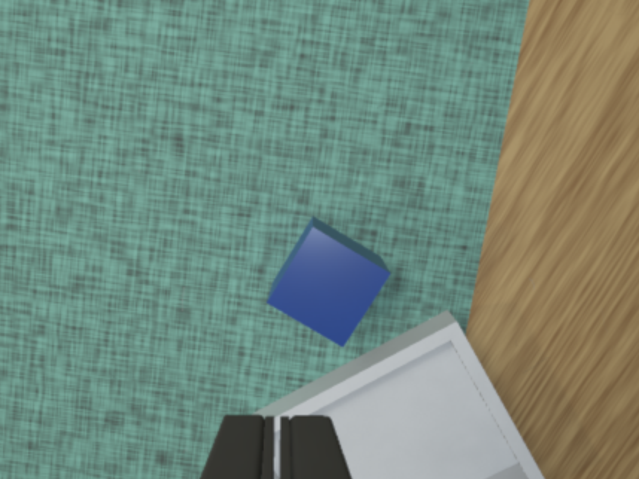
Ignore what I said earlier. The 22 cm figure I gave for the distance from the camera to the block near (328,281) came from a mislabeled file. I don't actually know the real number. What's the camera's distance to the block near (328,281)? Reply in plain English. It's about 23.9 cm away.
